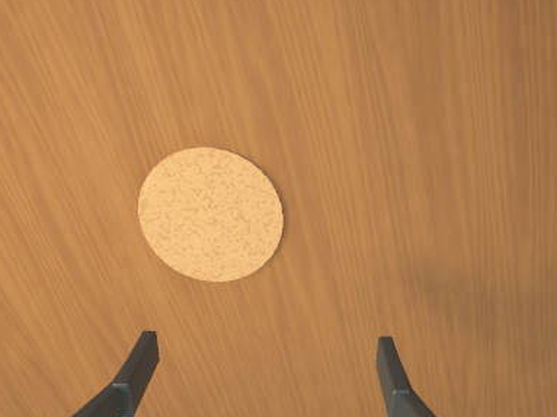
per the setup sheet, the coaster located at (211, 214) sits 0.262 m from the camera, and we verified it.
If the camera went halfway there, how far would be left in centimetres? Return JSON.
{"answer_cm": 13.1}
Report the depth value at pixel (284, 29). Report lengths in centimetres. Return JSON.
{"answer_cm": 22.3}
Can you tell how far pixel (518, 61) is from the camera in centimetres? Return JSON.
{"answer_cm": 21.8}
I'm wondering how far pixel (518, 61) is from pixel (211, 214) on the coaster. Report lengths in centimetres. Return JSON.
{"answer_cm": 19.5}
